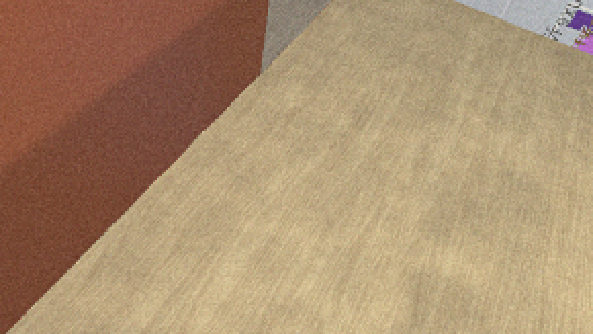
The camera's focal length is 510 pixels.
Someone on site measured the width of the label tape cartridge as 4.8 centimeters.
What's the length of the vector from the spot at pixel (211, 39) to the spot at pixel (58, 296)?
~70 centimeters.

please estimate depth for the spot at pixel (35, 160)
~72.4 centimeters.

